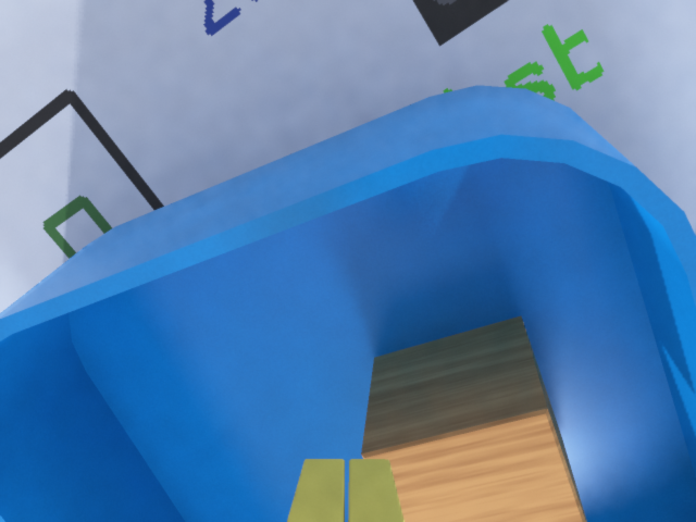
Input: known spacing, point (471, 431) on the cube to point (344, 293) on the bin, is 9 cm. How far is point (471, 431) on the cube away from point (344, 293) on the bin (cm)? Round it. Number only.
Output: 9
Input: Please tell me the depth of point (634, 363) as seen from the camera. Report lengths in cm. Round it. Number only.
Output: 29
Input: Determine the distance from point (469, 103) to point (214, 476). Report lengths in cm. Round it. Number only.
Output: 24
